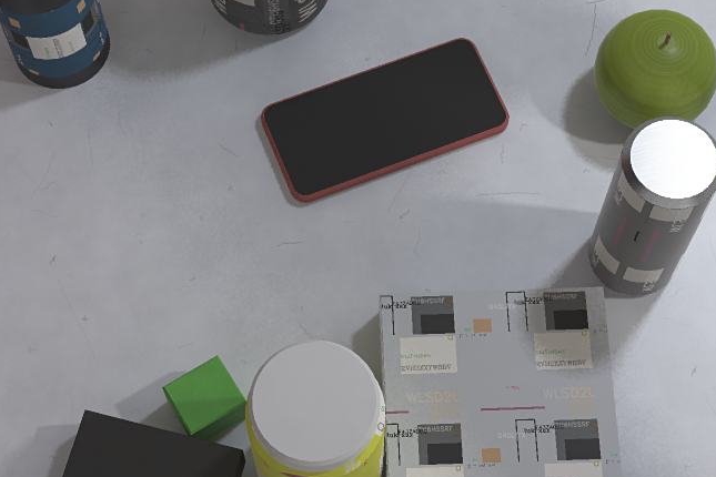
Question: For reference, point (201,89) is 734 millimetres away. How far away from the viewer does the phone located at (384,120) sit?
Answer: 721 millimetres

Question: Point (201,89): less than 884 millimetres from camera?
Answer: yes

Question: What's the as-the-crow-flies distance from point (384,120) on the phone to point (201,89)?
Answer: 88 millimetres

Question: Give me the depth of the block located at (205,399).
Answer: 653 millimetres

